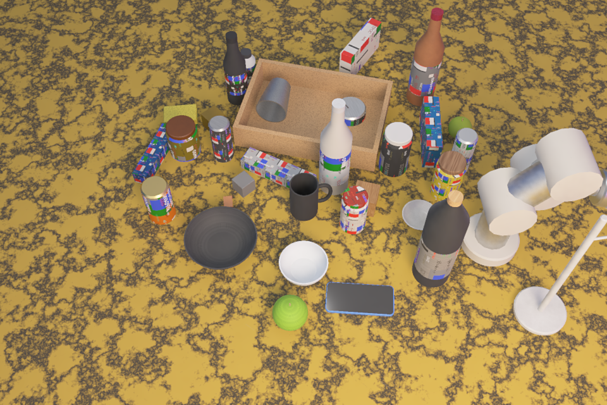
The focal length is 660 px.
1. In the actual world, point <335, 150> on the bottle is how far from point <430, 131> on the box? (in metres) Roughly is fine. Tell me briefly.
About 0.3 m, straight-line.
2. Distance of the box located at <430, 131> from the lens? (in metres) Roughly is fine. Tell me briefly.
Roughly 1.7 m.
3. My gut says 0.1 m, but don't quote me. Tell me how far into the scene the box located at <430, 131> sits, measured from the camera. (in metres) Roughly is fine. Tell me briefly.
The box located at <430, 131> sits about 1.7 m away.
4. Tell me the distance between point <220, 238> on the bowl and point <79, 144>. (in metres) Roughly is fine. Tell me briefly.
roughly 0.5 m
